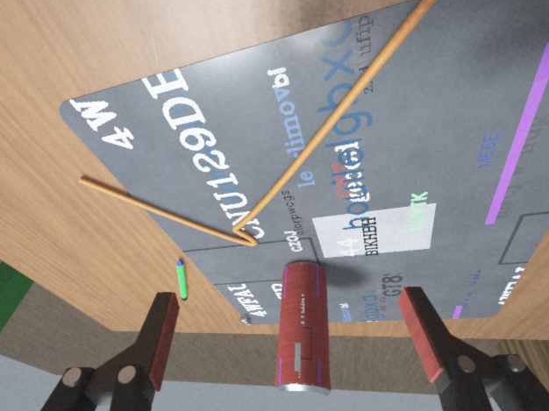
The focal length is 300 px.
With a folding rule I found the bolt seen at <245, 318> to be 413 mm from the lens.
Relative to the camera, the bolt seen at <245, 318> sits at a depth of 413 mm.
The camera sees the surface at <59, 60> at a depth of 168 mm.
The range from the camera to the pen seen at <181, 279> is 341 mm.
